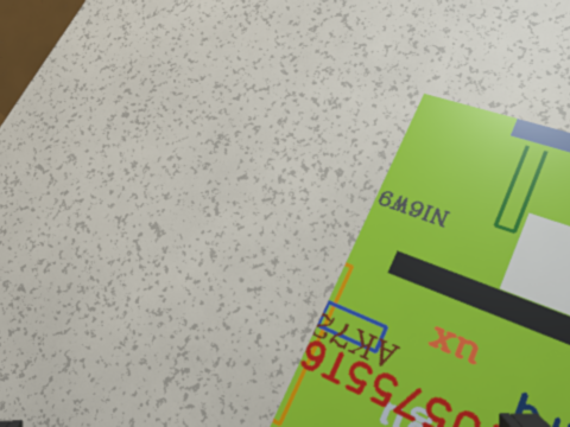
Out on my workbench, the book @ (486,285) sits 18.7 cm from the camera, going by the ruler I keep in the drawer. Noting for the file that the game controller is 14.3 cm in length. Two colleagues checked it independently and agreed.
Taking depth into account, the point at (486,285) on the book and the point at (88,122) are 19.1 cm apart.
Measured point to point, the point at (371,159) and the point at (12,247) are 16.1 cm apart.
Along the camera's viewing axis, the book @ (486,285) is 18.7 cm out.
